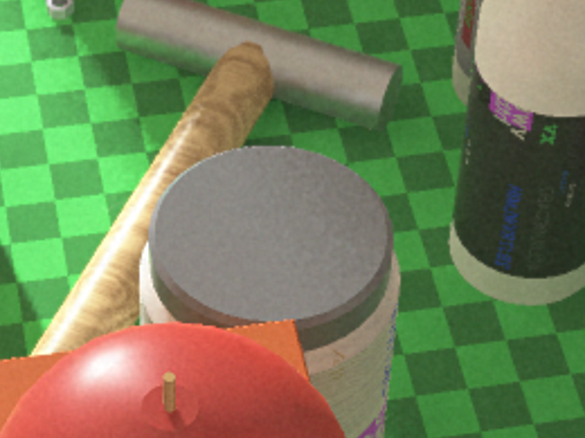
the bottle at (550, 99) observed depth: 683 mm
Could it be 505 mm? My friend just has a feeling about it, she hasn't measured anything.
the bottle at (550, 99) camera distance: 683 mm
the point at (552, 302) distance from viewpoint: 763 mm
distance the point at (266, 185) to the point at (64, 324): 126 mm
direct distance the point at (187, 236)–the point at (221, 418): 186 mm
